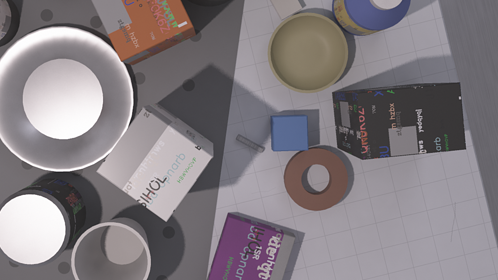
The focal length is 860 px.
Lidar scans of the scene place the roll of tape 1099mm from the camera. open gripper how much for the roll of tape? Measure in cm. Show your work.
Distance = 109.9 cm (your figure)
Edge pixels: (286, 164), (344, 193)
Apparent span = sqrt((344 - 286)^2 + (193 - 164)^2) = 65 px
Physical span = distance * apparent span / focal length = 109.9 * 65 / 860 = 8.3 cm
